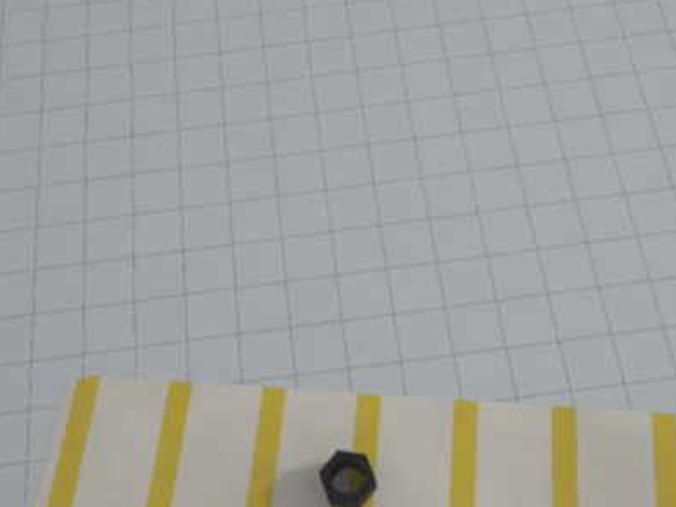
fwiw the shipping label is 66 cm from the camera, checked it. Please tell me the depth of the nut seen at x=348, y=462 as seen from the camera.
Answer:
~33.2 cm
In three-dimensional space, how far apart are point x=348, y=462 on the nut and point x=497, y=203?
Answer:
~11.3 cm
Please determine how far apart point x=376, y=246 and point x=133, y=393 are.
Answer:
~9.9 cm
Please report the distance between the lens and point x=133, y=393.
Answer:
~35.5 cm
